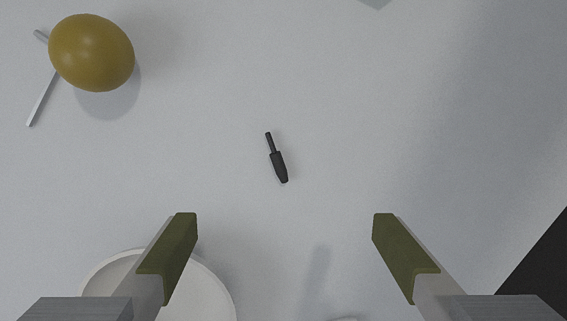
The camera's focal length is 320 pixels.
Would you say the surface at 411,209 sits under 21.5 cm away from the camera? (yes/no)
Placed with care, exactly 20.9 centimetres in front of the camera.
Yes
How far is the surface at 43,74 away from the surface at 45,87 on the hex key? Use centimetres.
0.9 cm
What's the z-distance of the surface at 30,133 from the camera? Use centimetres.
19.2 cm
